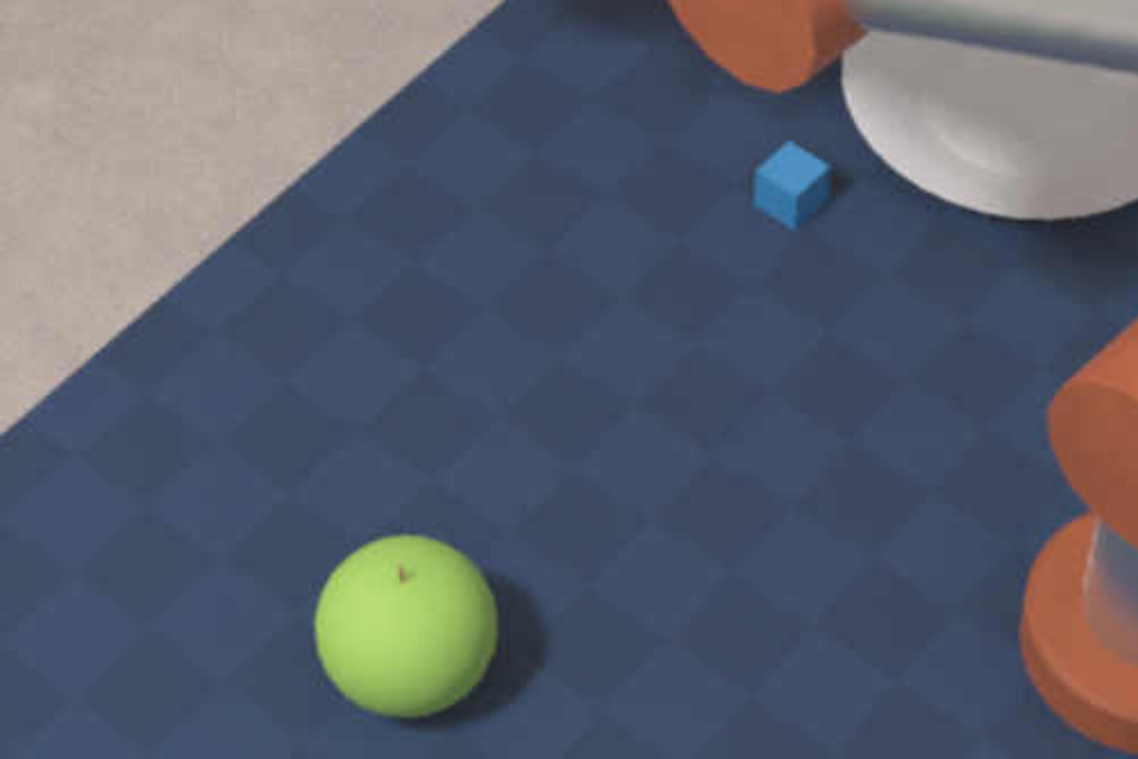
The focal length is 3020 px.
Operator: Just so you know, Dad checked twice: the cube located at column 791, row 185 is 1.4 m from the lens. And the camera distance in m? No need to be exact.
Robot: 1.4 m
